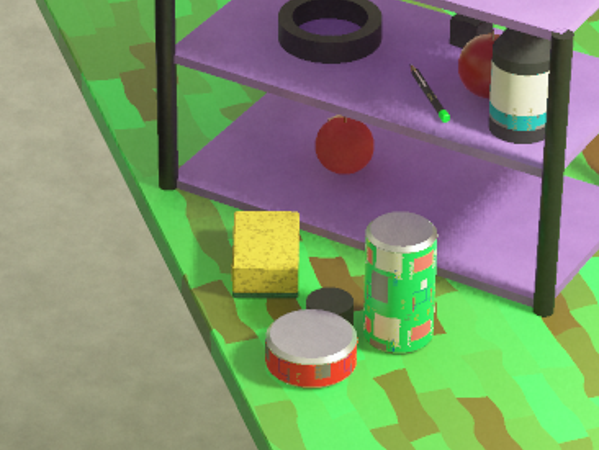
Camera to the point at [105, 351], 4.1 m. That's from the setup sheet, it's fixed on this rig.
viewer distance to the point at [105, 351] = 4.1 m
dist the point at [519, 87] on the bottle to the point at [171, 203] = 0.42 m
